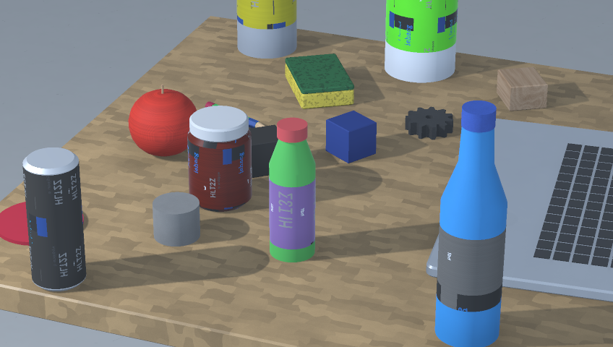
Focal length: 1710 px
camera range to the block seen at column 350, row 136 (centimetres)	189
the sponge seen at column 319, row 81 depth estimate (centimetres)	204
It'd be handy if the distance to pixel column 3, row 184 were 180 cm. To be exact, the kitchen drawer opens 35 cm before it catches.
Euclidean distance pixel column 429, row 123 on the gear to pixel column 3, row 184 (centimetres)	210
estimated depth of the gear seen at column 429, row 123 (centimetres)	196
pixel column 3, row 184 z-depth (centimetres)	389
